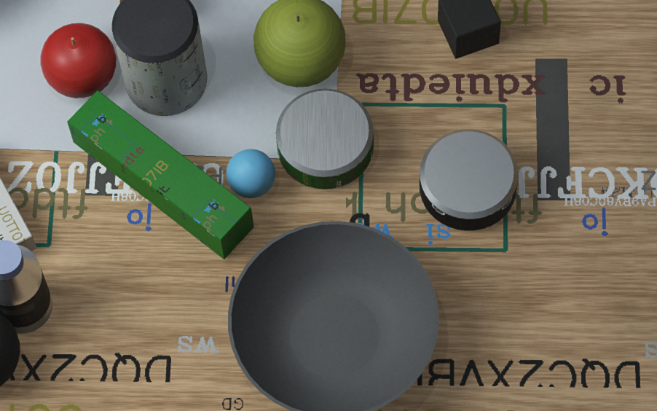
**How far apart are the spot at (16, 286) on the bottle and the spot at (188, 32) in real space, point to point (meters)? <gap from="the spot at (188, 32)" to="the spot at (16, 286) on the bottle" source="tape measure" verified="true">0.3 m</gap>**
0.3 m

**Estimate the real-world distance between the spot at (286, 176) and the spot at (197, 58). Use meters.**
0.15 m

